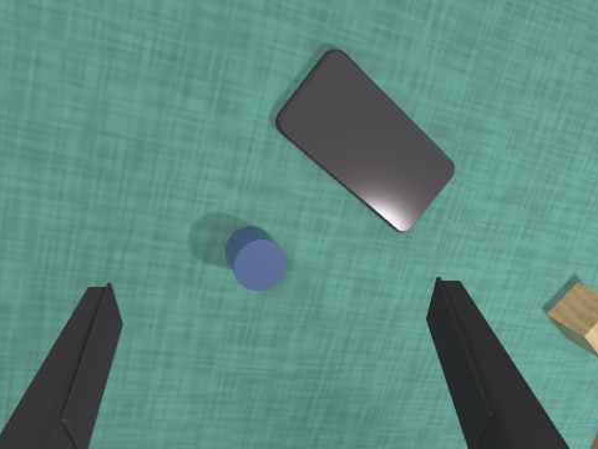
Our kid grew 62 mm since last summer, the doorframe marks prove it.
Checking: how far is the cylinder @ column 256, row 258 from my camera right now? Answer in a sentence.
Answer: The cylinder @ column 256, row 258 is at a depth of 366 mm.
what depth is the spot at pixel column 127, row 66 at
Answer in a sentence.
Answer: The depth of the spot at pixel column 127, row 66 is 330 mm.
